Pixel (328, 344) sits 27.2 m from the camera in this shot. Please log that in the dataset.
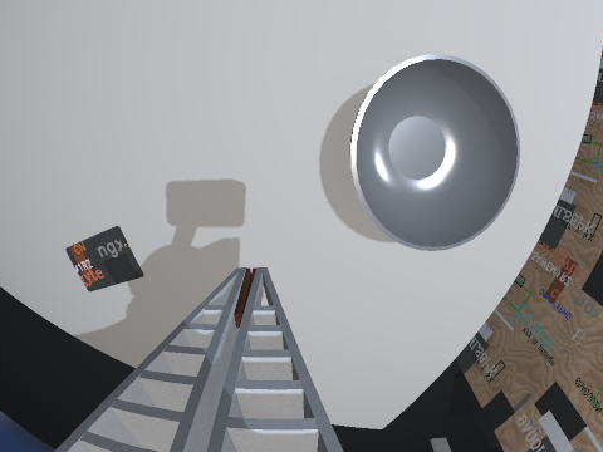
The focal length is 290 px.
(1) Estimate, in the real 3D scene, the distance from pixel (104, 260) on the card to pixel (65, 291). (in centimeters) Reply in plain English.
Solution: My estimate is 9.2cm.
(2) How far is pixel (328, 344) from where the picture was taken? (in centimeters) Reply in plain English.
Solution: It looks closer to 27.2cm, so I'd double-check that 27.2 m.
